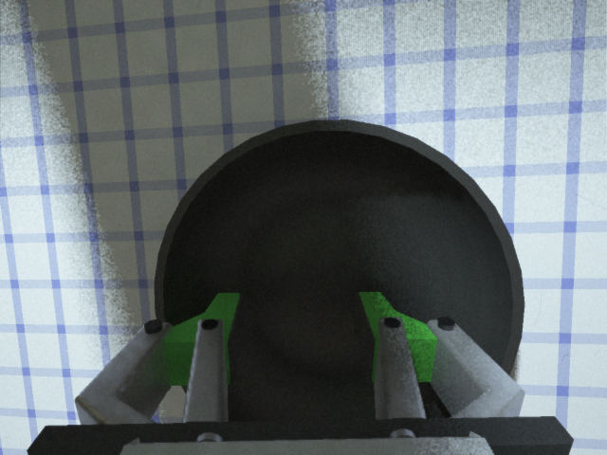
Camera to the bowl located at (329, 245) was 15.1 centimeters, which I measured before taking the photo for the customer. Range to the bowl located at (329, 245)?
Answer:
15.1 centimeters
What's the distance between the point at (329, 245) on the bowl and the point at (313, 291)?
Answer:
2.1 centimeters
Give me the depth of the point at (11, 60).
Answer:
16.6 centimeters
